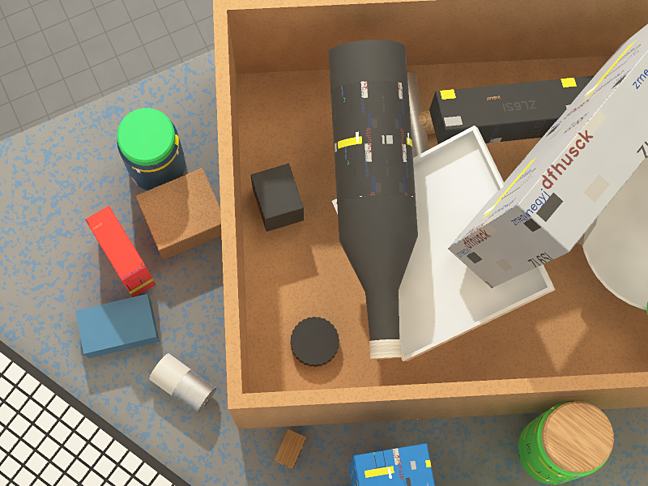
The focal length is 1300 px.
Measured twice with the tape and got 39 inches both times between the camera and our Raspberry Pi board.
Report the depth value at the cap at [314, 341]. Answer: 52.5 inches, roughly.
